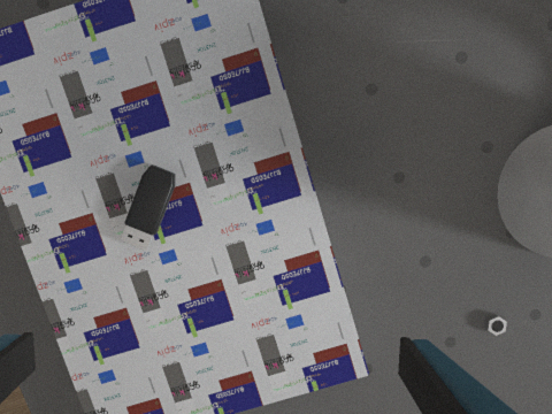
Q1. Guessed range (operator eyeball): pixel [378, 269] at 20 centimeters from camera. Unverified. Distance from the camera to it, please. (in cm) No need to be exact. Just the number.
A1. 23

